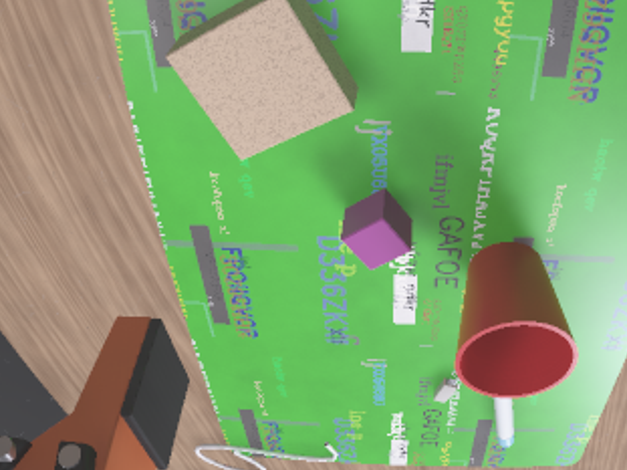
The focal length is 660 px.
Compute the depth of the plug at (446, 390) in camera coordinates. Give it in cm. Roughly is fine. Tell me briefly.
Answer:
It's 51 cm away.
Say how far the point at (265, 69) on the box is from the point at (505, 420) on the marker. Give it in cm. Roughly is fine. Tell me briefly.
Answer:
36 cm or so.
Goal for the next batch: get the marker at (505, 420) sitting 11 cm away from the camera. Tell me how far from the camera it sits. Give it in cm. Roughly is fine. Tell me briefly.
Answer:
Looks like 52 cm.
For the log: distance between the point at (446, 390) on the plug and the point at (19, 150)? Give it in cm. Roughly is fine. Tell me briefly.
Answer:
About 37 cm, straight-line.
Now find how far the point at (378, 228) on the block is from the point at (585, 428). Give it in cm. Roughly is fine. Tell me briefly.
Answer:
Around 32 cm.
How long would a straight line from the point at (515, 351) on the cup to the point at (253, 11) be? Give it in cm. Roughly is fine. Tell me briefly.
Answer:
Roughly 27 cm.
